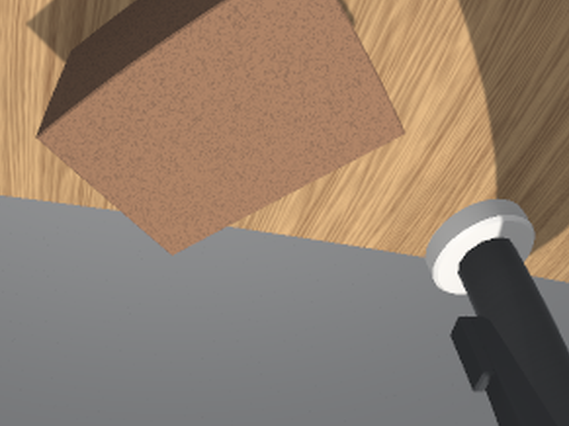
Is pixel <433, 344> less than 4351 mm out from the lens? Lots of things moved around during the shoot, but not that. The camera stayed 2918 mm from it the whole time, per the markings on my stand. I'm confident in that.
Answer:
yes
